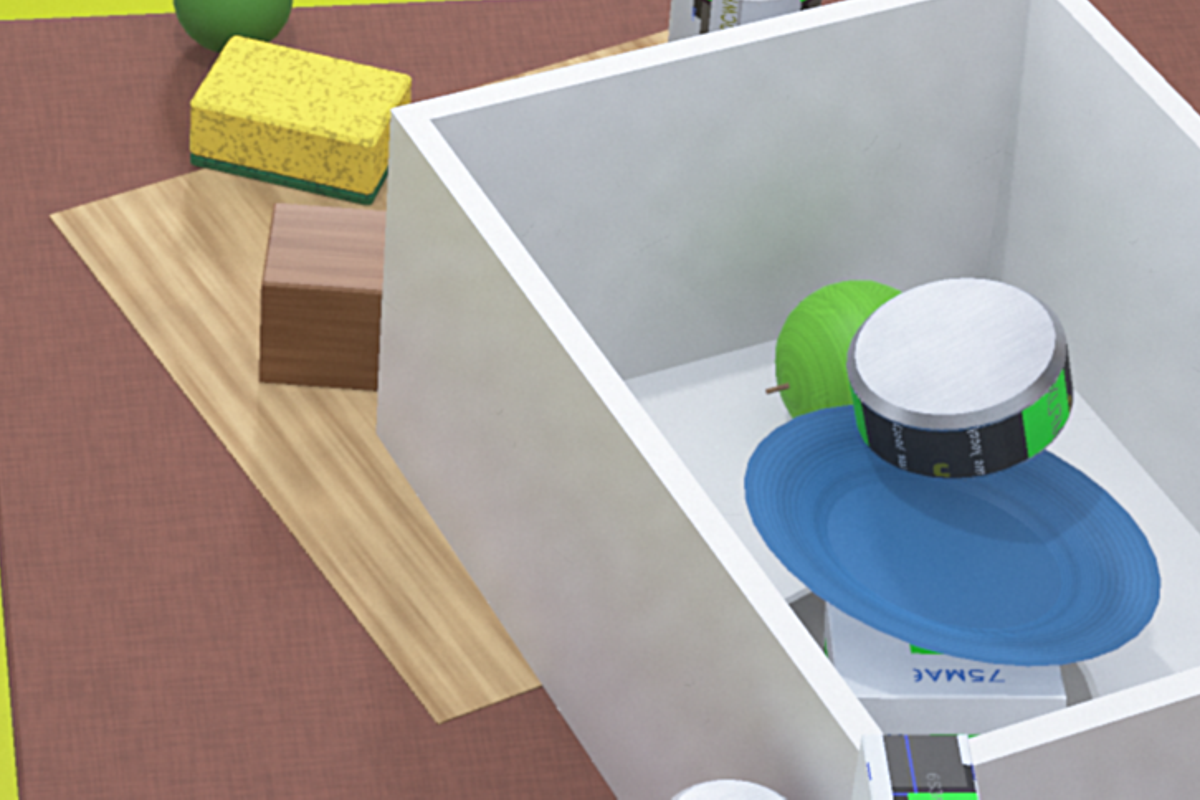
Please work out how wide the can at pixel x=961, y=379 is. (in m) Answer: Looks like 0.08 m.
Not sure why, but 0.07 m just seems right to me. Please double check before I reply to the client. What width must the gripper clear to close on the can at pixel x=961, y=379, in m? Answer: Something like 0.08 m.
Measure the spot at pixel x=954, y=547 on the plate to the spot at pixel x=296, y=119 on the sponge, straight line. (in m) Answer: That's roughly 0.41 m.
